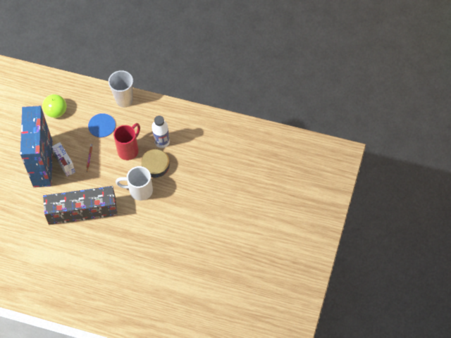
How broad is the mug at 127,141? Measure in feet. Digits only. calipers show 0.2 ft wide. 0.2
